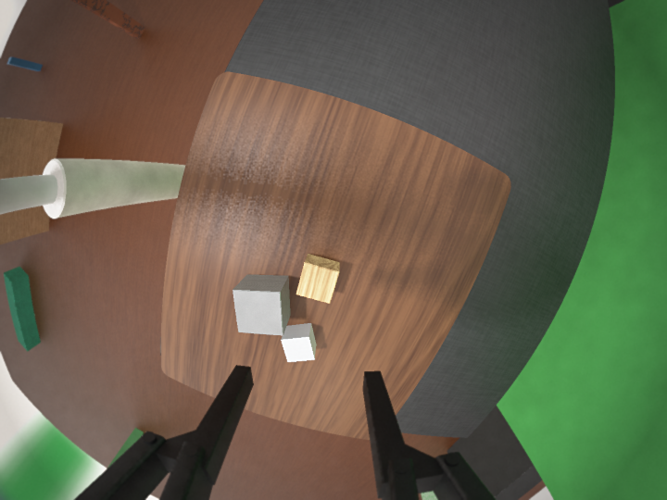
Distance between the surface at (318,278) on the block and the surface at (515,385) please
Around 55.2 cm.

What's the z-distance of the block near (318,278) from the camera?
Its depth is about 23.8 cm.

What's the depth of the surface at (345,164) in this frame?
Depth: 24.6 cm.

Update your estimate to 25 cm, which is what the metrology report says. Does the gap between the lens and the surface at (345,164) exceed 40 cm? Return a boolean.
False

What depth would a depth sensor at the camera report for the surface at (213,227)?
26.5 cm.

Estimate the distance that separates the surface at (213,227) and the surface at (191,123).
It comes to 105.6 cm.

